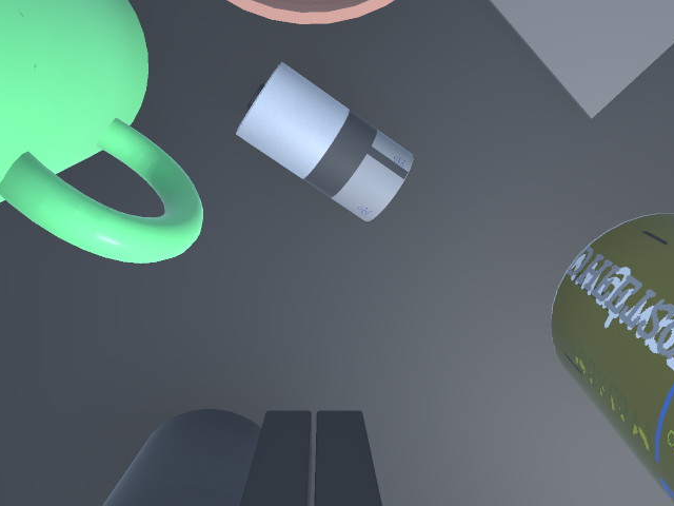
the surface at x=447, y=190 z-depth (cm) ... 22.1
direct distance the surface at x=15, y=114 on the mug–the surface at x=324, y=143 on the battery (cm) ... 9.3
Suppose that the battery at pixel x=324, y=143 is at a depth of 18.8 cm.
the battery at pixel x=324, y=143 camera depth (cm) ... 18.8
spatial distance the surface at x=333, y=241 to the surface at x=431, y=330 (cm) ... 5
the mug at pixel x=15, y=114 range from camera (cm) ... 11.2
